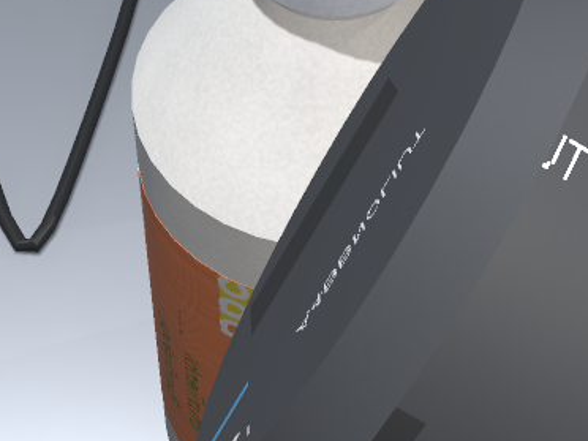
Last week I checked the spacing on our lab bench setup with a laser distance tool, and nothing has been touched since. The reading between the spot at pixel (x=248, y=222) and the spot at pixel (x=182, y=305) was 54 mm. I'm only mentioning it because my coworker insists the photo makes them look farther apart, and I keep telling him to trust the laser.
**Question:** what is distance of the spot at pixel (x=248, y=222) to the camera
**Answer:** Depth: 393 mm.

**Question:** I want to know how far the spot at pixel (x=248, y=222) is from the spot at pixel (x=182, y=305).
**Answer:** I get 54 mm.

